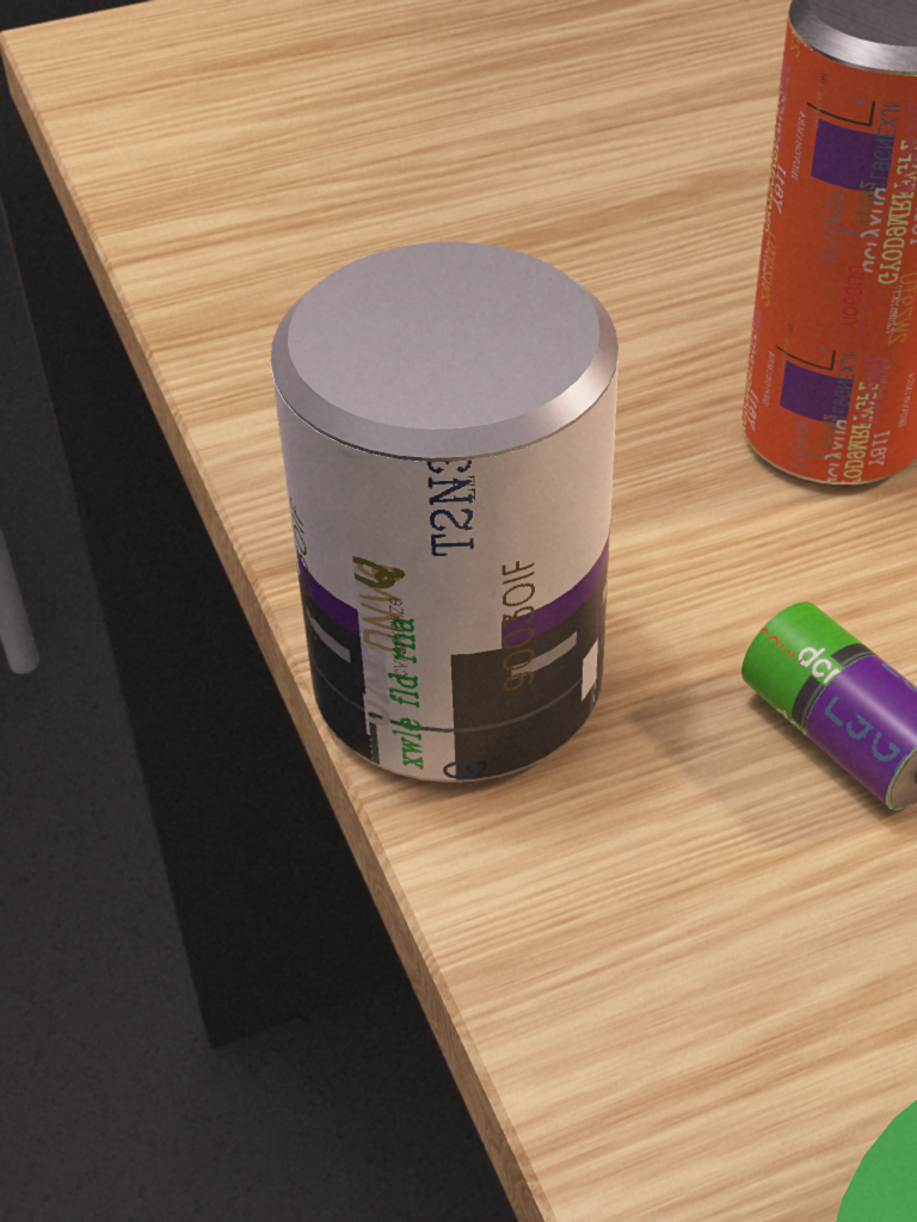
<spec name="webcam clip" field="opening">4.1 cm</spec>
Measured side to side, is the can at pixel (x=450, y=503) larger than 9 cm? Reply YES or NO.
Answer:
NO.
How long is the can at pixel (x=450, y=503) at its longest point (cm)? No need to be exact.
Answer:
13 cm.
